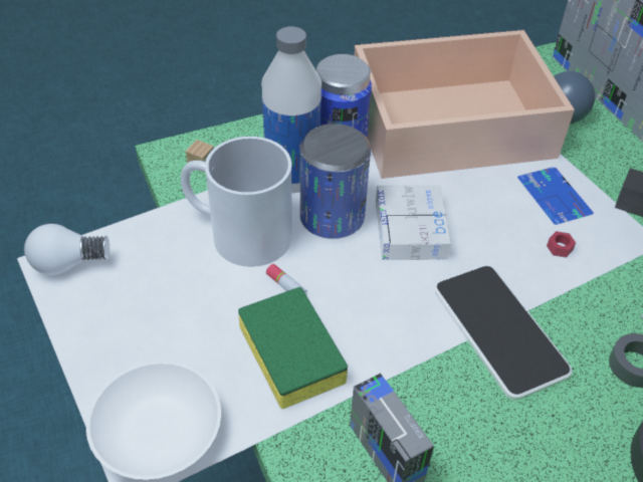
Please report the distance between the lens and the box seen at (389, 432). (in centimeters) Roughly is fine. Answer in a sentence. The camera is 65 centimetres from the box seen at (389, 432).
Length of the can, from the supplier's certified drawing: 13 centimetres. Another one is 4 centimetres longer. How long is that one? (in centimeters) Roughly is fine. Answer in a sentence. It works out to 17 centimetres.
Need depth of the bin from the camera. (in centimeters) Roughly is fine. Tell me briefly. 111 centimetres from the camera.
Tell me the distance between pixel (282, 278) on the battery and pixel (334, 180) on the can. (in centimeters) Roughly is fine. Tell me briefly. 12 centimetres
